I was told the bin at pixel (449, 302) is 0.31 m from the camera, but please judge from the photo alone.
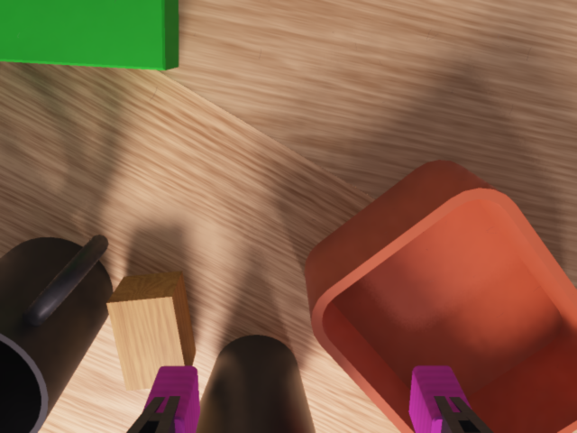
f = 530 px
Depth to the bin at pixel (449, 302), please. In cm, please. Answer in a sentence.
The distance from the camera to the bin at pixel (449, 302) is 34.6 centimeters.
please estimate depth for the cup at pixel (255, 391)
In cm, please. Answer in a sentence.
Relative to the camera, the cup at pixel (255, 391) sits at a depth of 28.4 centimeters.
